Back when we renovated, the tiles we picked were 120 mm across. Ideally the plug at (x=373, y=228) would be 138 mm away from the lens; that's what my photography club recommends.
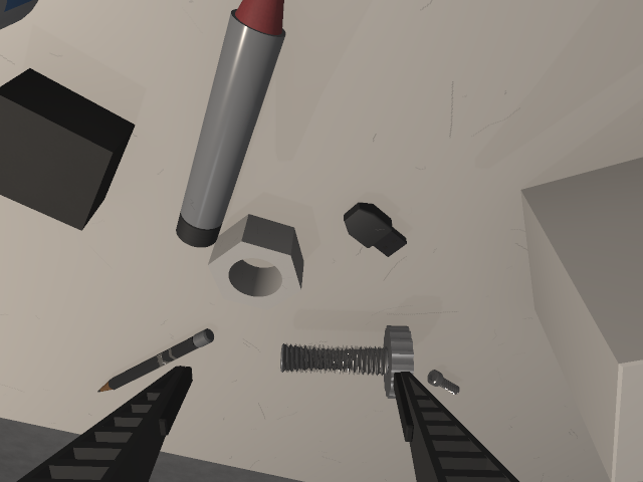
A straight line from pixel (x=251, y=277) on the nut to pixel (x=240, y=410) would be 142 mm long.
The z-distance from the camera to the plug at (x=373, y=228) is 200 mm.
